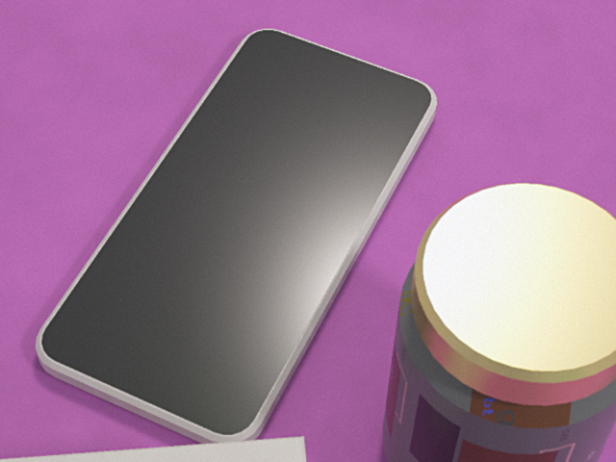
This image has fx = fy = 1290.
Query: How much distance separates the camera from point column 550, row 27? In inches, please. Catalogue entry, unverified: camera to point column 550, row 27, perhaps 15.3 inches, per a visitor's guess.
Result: 19.1 inches.
